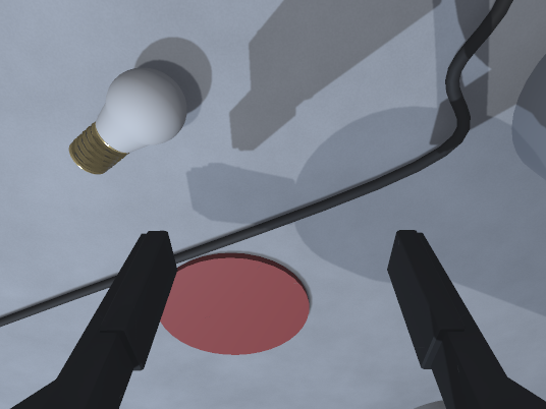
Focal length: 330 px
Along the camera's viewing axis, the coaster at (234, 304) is 209 mm out.
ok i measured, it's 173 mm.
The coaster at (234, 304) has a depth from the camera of 173 mm.
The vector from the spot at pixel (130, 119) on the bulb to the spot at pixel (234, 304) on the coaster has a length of 111 mm.
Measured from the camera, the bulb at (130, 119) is 94 mm away.
